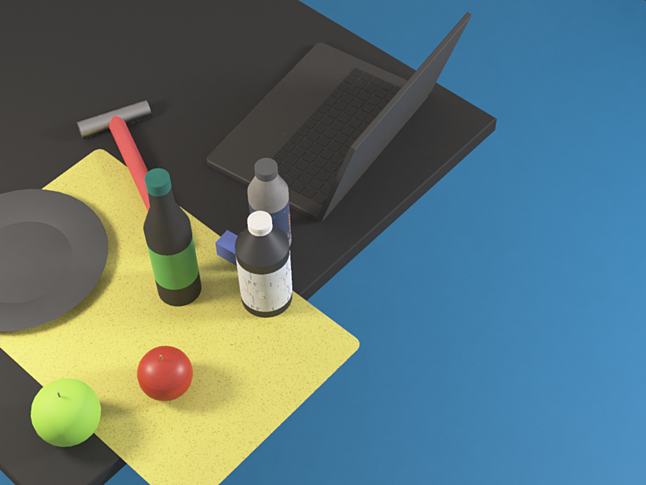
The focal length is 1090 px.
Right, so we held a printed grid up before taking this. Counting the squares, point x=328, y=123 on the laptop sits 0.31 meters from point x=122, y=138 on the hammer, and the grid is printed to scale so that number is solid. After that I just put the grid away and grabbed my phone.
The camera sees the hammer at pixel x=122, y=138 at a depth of 1.63 meters.
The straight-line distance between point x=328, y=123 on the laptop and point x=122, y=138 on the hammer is 0.31 meters.
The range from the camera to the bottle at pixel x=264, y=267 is 1.37 meters.
